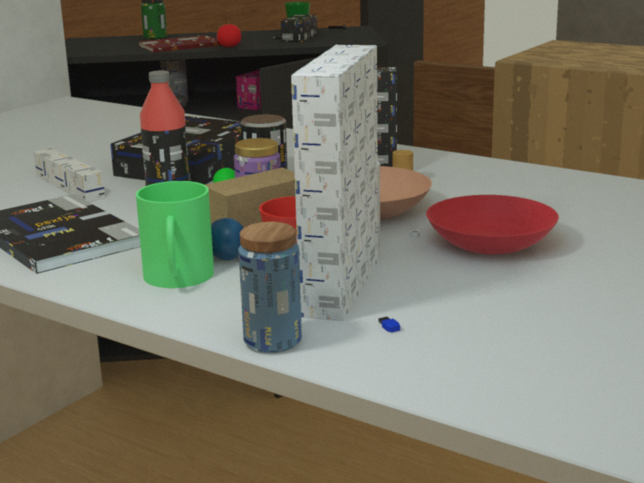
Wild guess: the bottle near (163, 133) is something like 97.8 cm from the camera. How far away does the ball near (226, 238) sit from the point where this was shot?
Somewhere near 132.4 cm.
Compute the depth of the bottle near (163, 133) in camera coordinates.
Approximately 153.7 cm.
